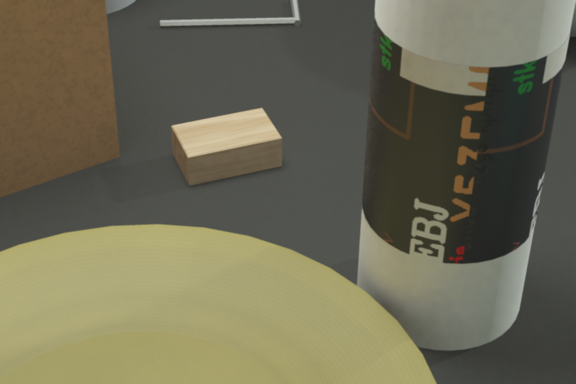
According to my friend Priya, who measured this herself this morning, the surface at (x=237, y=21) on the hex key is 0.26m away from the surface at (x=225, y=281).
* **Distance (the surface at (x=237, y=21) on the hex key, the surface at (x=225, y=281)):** 0.26m
